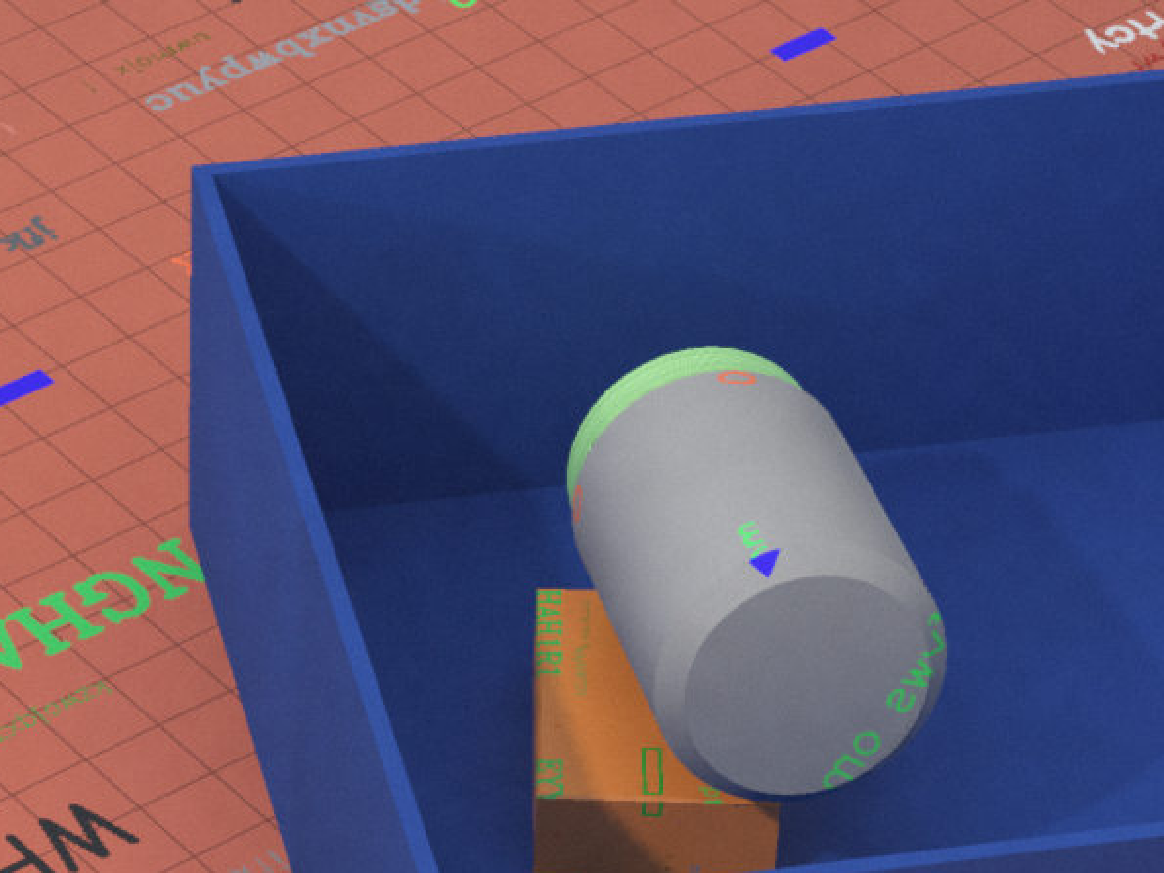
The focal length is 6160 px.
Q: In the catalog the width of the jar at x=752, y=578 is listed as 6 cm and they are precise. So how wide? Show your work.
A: Actual size ≈ 6.0 cm (your figure)
There's nothing to calculate: the width is 6.0 cm.
